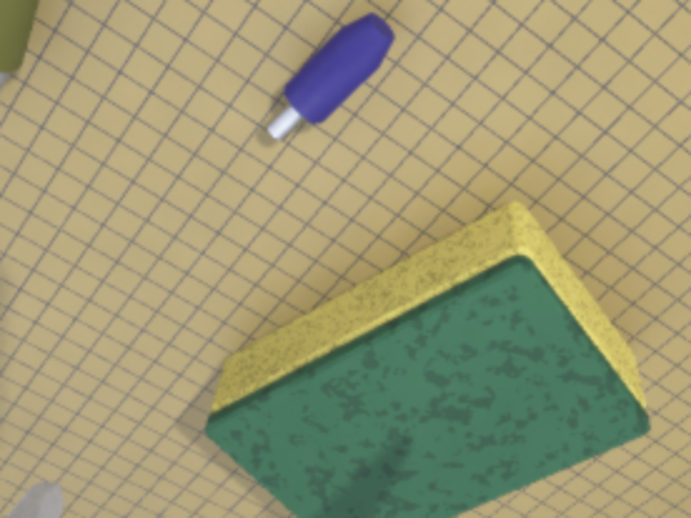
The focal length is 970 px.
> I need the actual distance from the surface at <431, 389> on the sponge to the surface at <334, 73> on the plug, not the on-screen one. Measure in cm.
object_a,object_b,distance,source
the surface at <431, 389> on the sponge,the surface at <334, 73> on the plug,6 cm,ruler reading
6 centimeters
